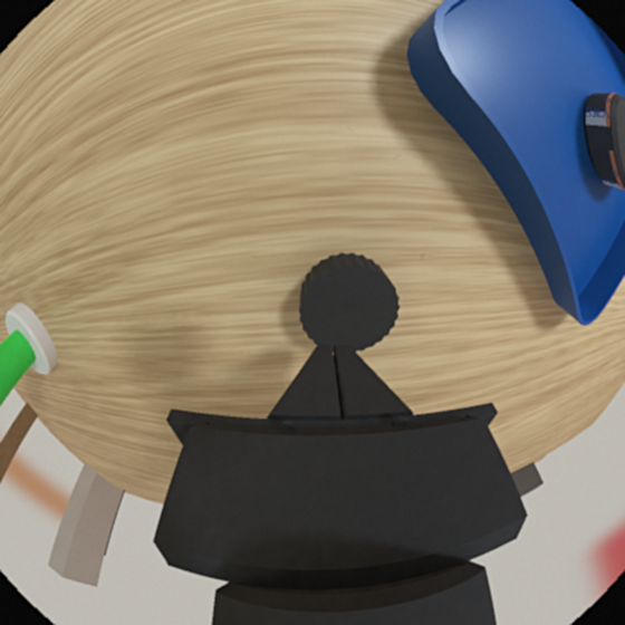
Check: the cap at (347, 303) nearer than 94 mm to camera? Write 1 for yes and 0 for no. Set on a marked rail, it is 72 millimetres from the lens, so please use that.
1

